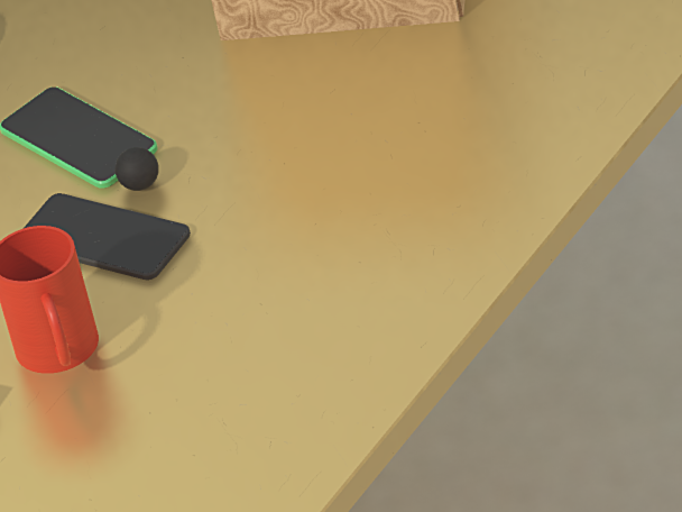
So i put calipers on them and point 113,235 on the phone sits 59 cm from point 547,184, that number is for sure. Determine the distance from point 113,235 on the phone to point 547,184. 59 cm
